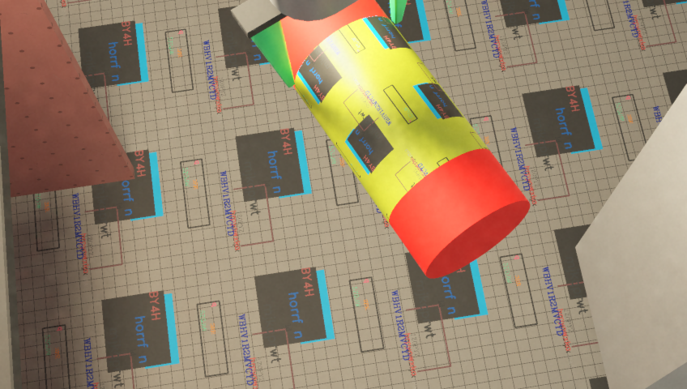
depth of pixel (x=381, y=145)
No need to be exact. 64 centimeters
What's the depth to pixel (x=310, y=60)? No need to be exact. 67 centimeters
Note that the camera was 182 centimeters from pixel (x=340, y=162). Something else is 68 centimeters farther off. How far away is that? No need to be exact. 250 centimeters
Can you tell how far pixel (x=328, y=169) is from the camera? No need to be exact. 182 centimeters
